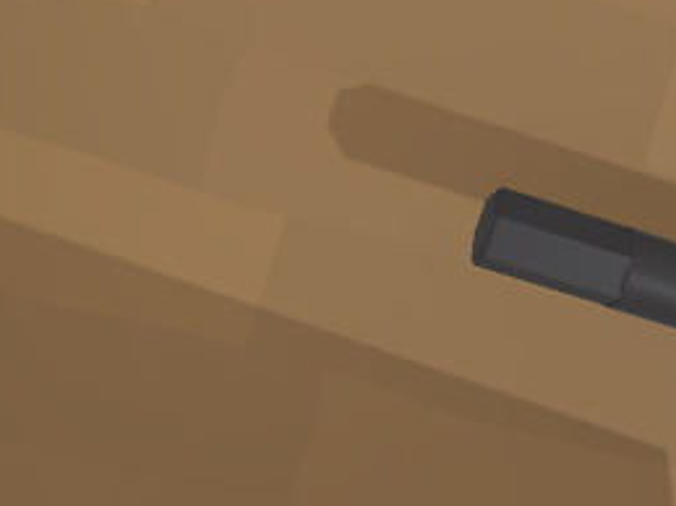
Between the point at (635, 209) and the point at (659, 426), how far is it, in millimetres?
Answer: 18 millimetres
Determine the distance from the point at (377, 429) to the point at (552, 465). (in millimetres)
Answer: 14 millimetres
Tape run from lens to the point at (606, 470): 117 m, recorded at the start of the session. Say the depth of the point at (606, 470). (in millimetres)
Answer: About 117 millimetres, going by the photo. Is 117 m a typo?
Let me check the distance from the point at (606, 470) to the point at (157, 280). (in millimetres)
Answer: 39 millimetres
